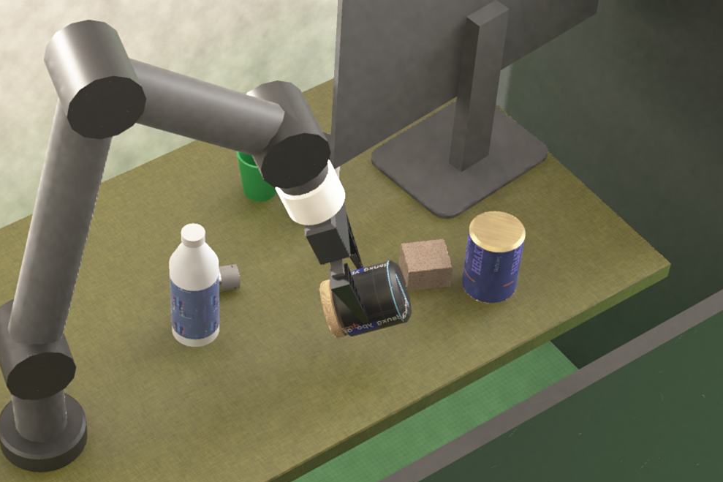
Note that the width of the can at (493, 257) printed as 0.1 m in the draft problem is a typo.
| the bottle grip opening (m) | 0.06 |
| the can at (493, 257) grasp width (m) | 0.07 |
